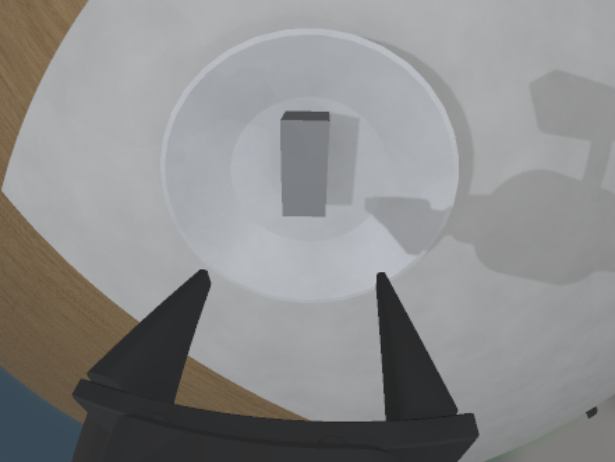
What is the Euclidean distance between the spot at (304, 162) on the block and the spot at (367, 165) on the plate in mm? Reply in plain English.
The direct distance between the spot at (304, 162) on the block and the spot at (367, 165) on the plate works out to 41 mm.

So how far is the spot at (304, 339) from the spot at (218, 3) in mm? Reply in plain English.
The spot at (304, 339) and the spot at (218, 3) are 259 mm apart.

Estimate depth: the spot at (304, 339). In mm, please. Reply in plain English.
Relative to the camera, the spot at (304, 339) sits at a depth of 272 mm.

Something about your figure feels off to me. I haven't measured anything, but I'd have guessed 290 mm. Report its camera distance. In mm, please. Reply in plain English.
The spot at (304, 339) sits 272 mm from the camera.

